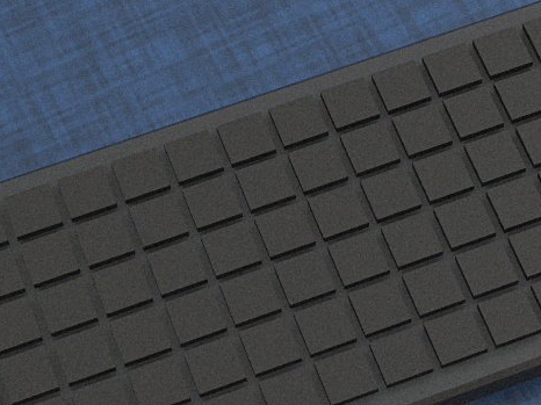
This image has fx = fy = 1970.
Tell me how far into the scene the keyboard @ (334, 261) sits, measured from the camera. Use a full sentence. The keyboard @ (334, 261) has a depth from the camera of 65.1 centimetres.
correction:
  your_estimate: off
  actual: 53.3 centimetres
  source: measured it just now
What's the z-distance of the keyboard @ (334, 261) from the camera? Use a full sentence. In camera coordinates, the keyboard @ (334, 261) has a depth of 53.3 centimetres.
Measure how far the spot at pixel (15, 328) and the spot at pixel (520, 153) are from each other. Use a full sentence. The spot at pixel (15, 328) and the spot at pixel (520, 153) are 14.7 centimetres apart.
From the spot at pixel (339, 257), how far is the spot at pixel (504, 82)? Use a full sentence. The straight-line distance between the spot at pixel (339, 257) and the spot at pixel (504, 82) is 7.2 centimetres.
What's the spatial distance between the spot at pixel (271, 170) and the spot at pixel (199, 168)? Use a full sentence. A straight line from the spot at pixel (271, 170) to the spot at pixel (199, 168) would be 2 centimetres long.
